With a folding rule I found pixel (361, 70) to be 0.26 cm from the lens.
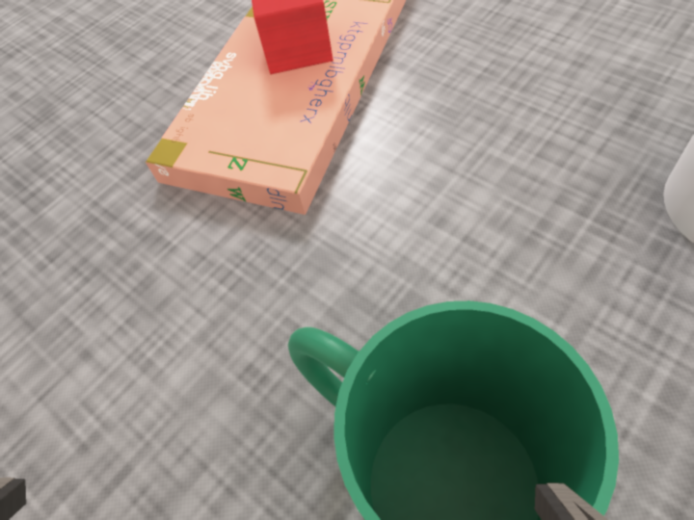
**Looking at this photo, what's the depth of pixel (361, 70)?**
0.26 cm can't be right. It looks like about 35.3 cm.

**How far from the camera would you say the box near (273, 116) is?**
It's 33.3 cm away.

